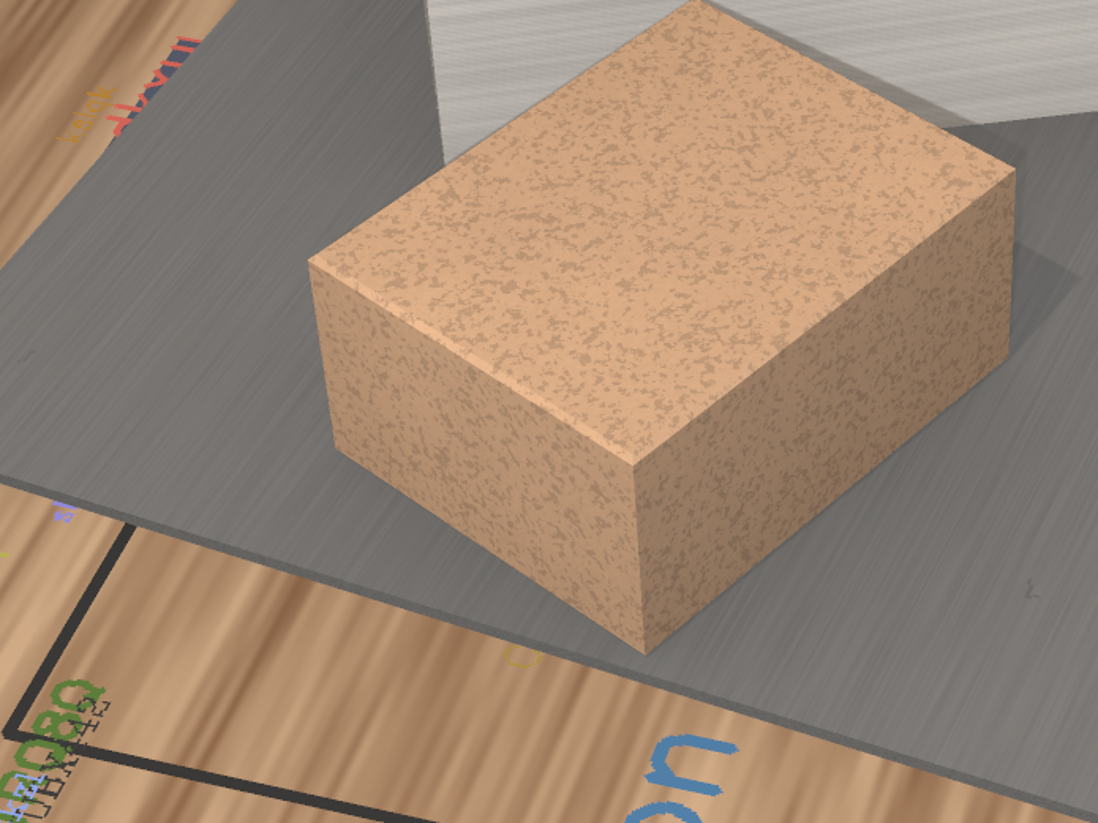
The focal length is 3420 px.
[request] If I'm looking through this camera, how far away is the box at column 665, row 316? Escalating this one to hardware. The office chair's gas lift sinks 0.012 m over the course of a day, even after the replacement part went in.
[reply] Maybe 0.418 m.
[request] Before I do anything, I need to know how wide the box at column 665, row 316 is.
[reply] roughly 0.081 m
